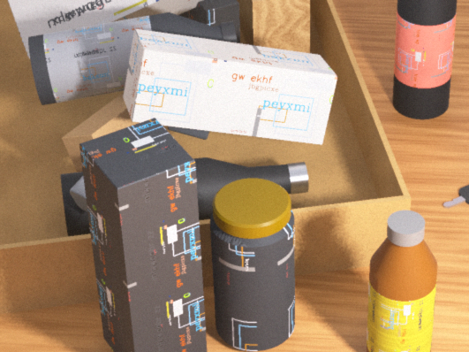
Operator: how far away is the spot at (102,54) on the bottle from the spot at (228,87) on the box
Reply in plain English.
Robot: In the real scene, the spot at (228,87) on the box and the spot at (102,54) on the bottle are separated by 0.147 meters, point to point.
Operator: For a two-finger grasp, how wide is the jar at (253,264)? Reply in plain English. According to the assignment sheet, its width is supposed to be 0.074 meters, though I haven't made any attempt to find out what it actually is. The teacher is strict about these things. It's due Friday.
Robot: The jar at (253,264) measures 0.069 meters across.
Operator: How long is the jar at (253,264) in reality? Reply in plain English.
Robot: The longest visible dimension of the jar at (253,264) is 0.152 meters.
